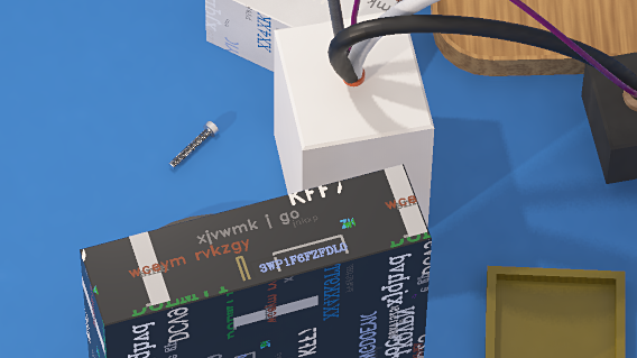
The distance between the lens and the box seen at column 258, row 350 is 248 cm.
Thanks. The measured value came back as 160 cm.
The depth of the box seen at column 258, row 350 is 160 cm.
